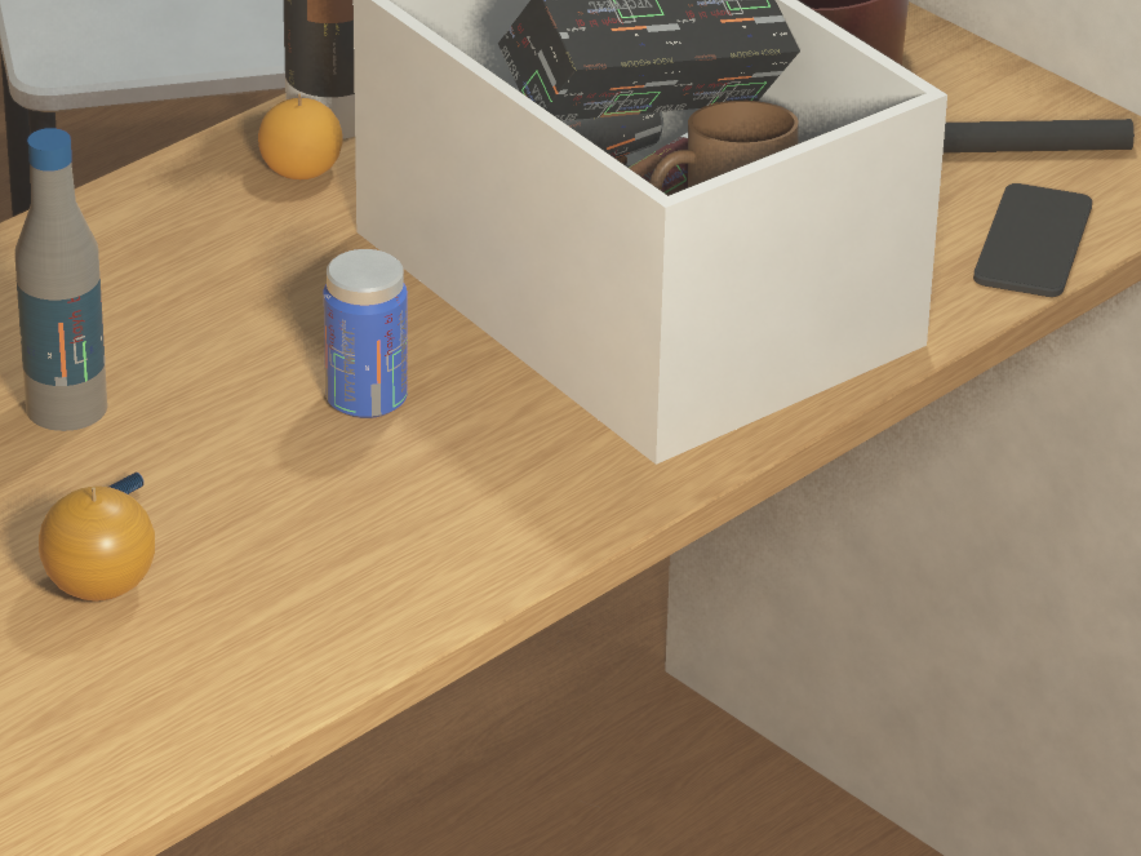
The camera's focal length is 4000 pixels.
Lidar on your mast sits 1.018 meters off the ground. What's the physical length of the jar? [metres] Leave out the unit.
0.12
